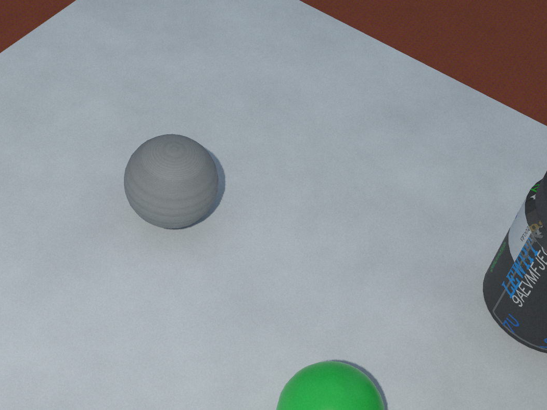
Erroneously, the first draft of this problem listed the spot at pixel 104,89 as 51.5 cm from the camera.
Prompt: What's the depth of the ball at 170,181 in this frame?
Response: 49 cm.

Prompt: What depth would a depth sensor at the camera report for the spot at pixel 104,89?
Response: 59.3 cm.

